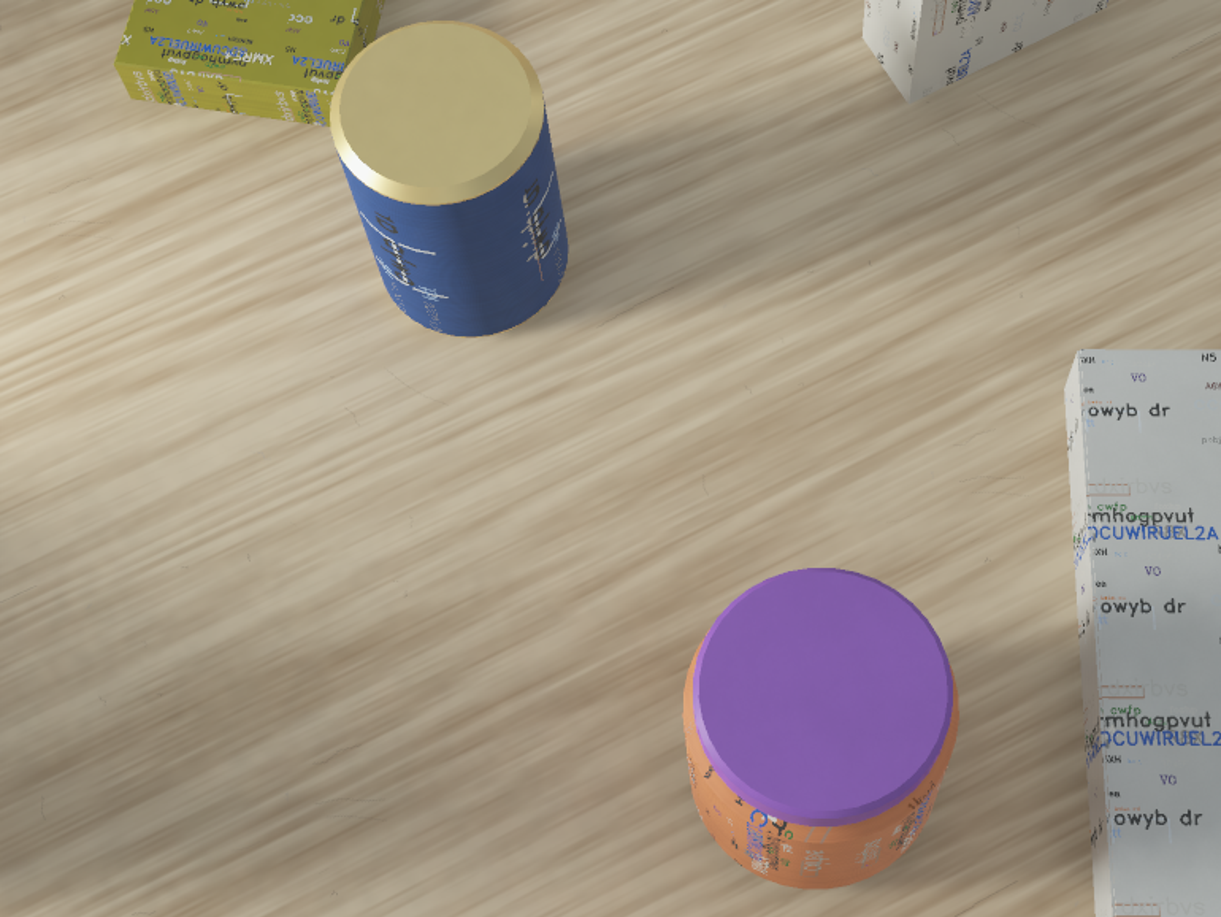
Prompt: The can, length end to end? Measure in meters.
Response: 0.124

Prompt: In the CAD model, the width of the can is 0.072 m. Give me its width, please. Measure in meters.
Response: 0.072

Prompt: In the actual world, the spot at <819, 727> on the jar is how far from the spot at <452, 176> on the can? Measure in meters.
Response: 0.227

